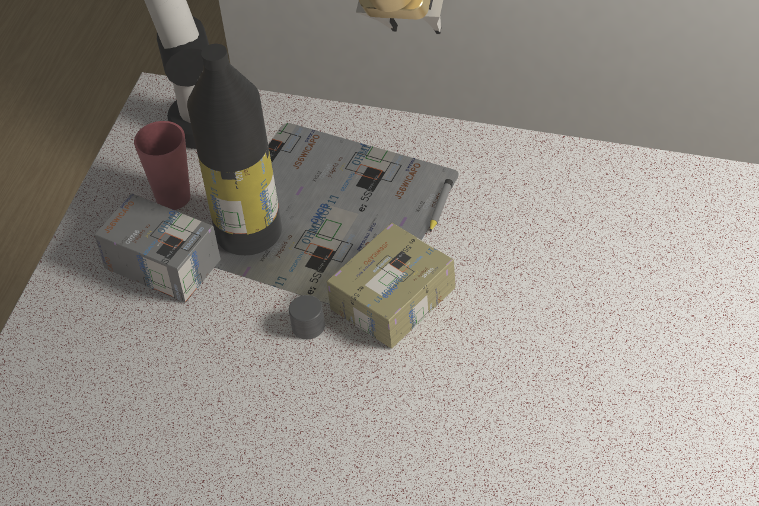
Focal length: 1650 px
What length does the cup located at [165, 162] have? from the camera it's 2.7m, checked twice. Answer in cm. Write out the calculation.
Distance from the camera = 270.0 cm (your figure)
Edges: (157, 121), (165, 206)
Apparent size = sqrt((165 - 157)**2 + (206 - 121)**2) = 85 px
Real size = distance from the camera * apparent size / focal length = 270.0 * 85 / 1650 = 13.9 cm
